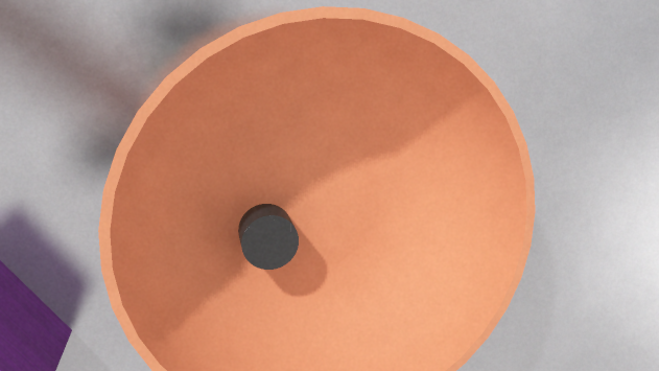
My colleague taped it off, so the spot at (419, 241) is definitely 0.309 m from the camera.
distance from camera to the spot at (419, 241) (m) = 0.309
